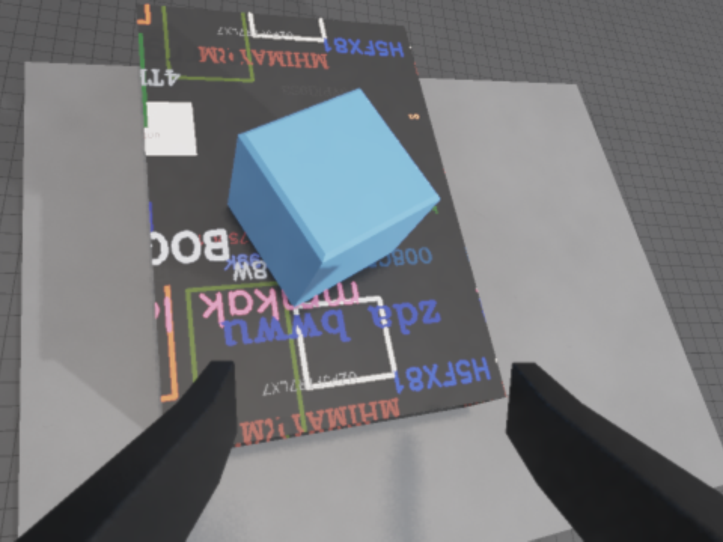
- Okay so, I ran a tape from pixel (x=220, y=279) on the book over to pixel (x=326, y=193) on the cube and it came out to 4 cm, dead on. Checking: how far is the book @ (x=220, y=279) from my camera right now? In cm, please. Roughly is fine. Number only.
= 13
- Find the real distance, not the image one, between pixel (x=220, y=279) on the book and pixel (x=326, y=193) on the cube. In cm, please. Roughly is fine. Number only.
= 4
